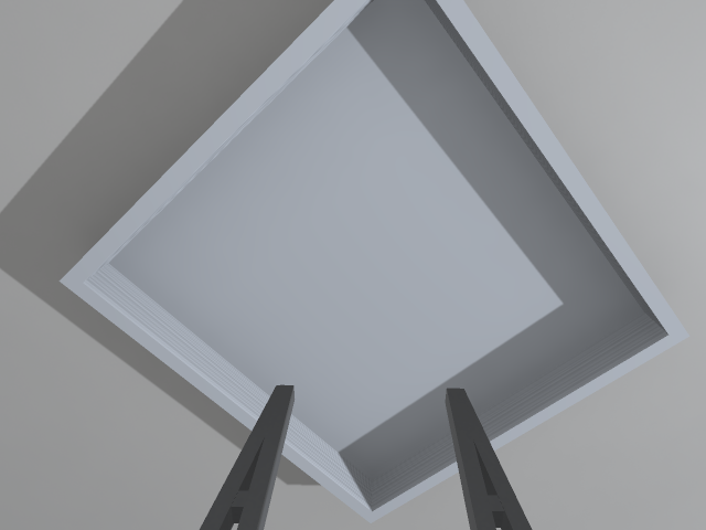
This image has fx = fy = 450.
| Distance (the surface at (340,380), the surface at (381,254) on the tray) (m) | 0.07 |
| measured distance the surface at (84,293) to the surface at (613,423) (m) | 0.24 |
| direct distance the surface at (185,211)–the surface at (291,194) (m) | 0.04 |
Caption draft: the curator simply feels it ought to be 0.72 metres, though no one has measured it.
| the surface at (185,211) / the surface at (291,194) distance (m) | 0.04 |
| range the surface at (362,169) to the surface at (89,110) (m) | 0.1 |
